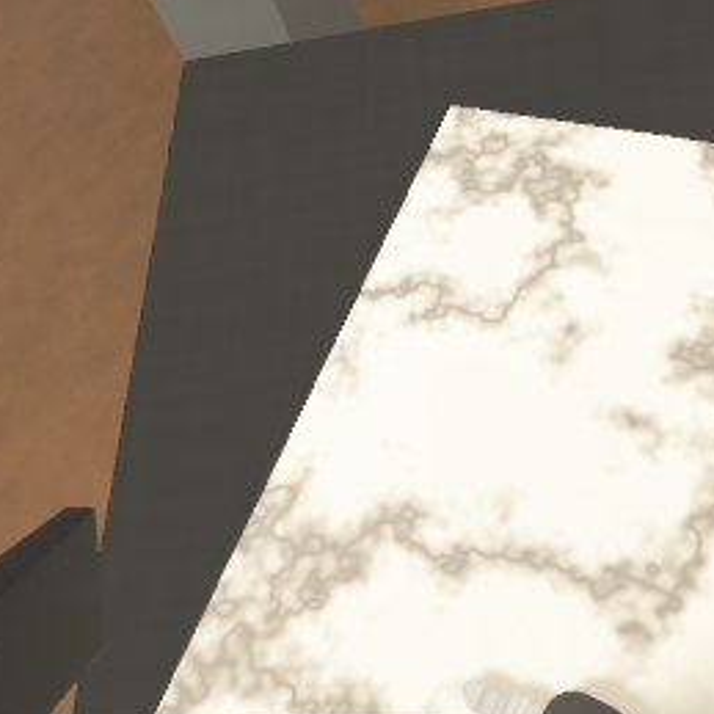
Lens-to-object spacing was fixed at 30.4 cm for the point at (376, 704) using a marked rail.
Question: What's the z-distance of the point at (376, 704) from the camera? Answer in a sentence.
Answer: You said it's 30.4 cm.

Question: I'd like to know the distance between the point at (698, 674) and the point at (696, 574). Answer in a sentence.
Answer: I get 3 cm.

